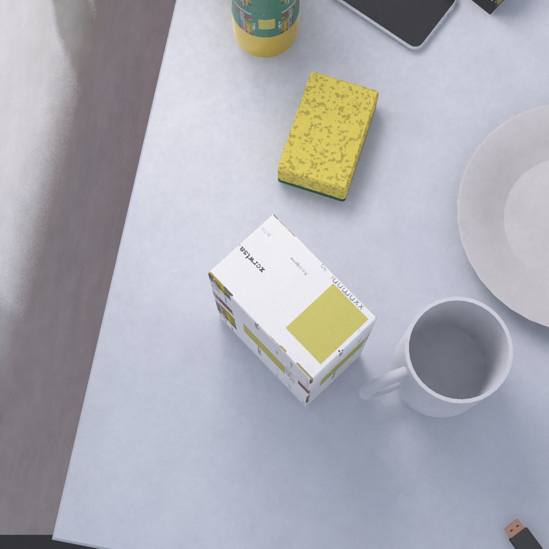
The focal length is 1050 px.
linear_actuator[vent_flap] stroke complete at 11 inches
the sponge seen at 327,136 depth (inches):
35
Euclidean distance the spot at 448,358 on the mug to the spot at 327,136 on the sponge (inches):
8
